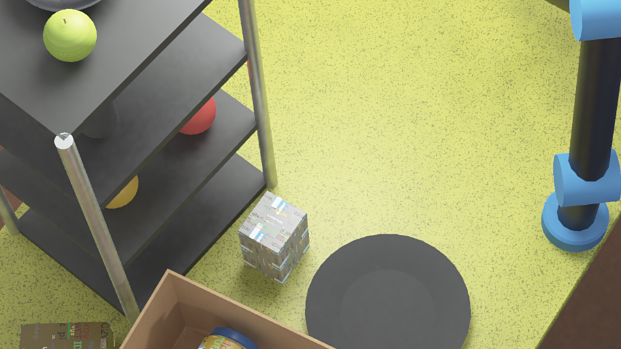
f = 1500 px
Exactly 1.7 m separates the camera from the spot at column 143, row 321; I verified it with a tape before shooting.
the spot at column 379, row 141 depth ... 2 m.
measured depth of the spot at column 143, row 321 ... 1.7 m.
